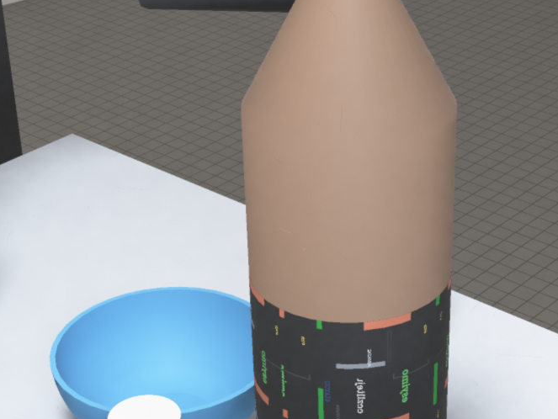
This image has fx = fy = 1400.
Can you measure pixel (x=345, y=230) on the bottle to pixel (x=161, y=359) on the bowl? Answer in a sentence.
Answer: They're about 27.7 centimetres apart.
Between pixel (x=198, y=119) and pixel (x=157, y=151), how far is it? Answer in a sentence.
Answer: That's roughly 18 centimetres.
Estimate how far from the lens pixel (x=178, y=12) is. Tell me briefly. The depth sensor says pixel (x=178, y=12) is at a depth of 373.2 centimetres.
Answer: 373.2 centimetres from the camera.
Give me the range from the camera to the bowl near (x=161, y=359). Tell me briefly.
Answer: Depth: 79.6 centimetres.
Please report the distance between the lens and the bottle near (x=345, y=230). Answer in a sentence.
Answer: It's 54.7 centimetres away.
